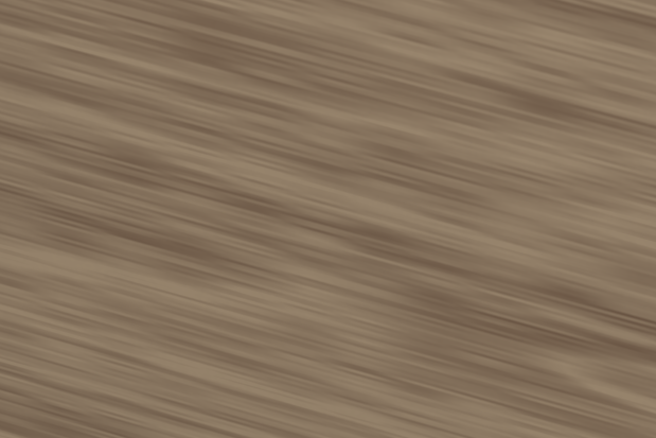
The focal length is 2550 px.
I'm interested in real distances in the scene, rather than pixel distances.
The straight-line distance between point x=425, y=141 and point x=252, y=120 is 2.1 cm.
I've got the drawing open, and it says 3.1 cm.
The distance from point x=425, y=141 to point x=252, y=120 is 3.1 cm.
